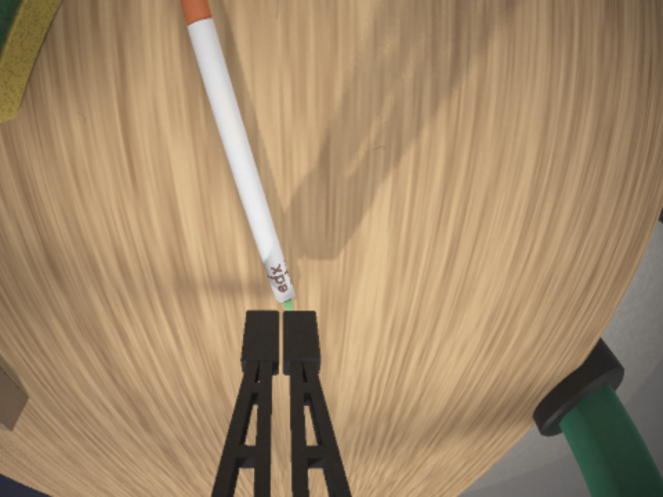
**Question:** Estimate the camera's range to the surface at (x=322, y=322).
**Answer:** approx. 13 cm

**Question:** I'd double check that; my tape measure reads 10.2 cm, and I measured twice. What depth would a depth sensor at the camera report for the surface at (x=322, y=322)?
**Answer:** 10.2 cm

